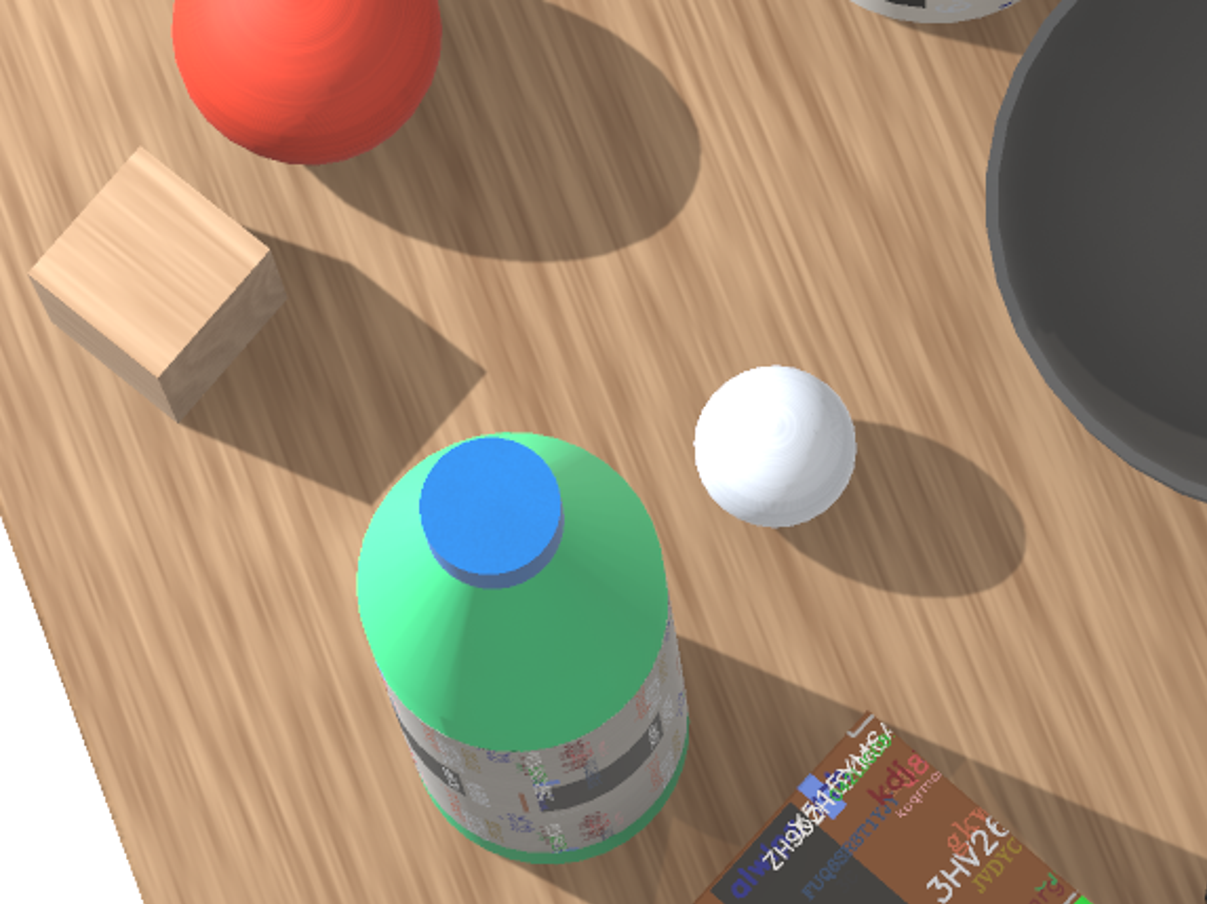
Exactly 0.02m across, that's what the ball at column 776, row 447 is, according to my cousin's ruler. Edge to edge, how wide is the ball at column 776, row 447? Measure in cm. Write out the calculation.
Actual size ≈ 2.0 cm (from the question)
No estimate is needed, so the answer is 2.0 cm.
